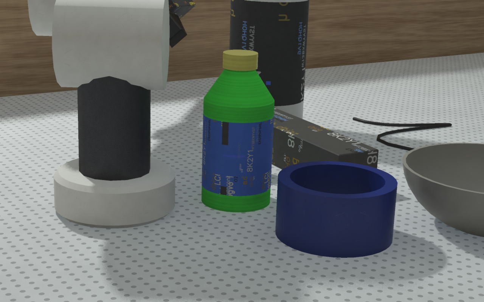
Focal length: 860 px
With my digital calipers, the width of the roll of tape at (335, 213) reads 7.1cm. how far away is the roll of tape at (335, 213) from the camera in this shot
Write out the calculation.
Real size ≈ 7.1 cm (given)
Edges: (276, 205), (394, 213)
Size in pixels = √((394 - 276)² + (213 - 205)²) = 118 px
Depth = focal length · real size / size in pixels = 860 · 7.1 / 118 = 51.7 cm
